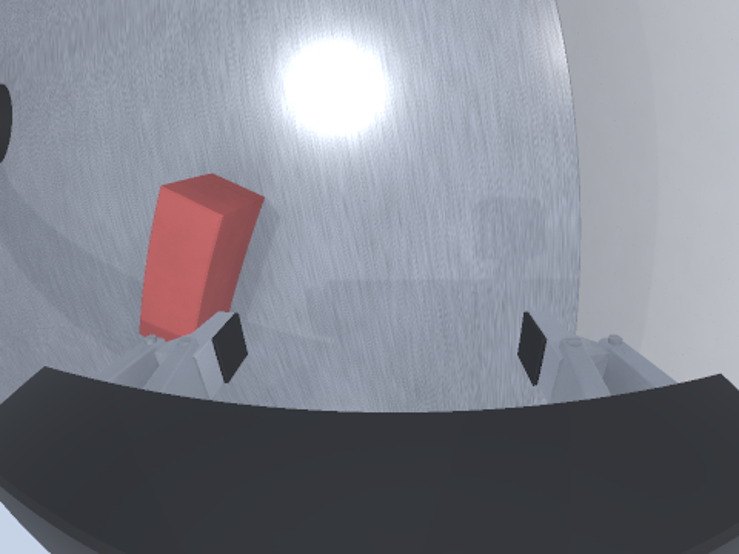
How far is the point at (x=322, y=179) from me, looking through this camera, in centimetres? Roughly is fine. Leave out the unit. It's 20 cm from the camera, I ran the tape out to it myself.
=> 20
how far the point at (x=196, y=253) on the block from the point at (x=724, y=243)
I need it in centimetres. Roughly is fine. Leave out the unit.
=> 50
